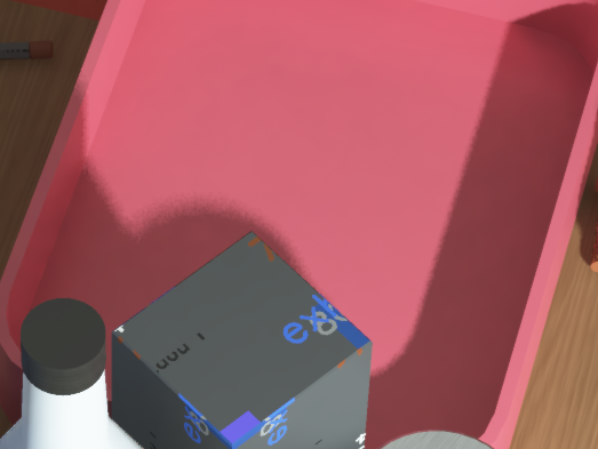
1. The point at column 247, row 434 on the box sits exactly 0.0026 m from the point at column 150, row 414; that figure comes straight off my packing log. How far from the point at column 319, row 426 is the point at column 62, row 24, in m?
0.38 m
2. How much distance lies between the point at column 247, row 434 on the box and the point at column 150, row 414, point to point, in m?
Roughly 0.06 m. The 0.0026 m figure must have the wrong number or unit.
